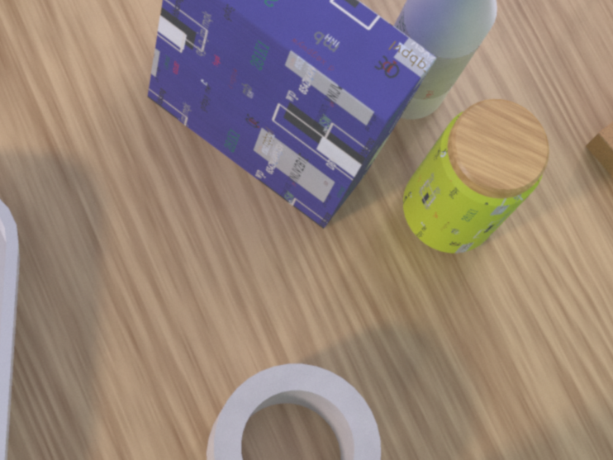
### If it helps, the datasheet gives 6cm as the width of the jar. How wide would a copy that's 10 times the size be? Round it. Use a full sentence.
That comes to 60cm.

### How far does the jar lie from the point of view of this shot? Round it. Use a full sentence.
Along the camera's viewing axis, the jar is 79cm out.

